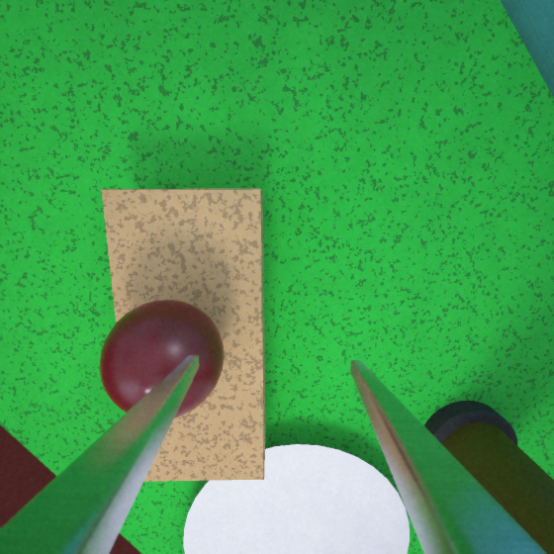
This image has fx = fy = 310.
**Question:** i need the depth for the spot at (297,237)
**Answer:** 28.1 cm

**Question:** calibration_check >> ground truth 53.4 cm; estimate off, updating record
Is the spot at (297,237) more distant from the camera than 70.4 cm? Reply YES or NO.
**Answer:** NO

